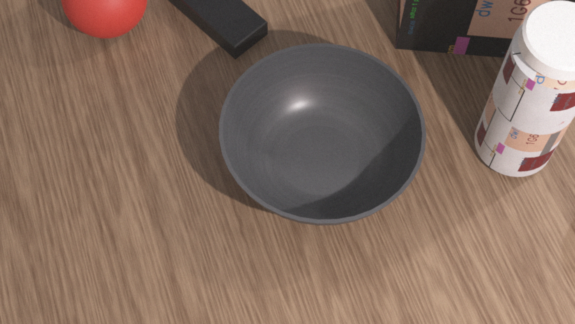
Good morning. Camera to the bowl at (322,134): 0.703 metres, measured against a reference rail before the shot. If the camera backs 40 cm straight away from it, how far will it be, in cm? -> Going by the figure you gave, it's 110.3 cm.
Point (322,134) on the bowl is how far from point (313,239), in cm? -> 8.7 cm
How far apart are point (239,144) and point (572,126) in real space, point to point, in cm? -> I get 26.5 cm.
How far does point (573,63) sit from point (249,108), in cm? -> 24.1 cm
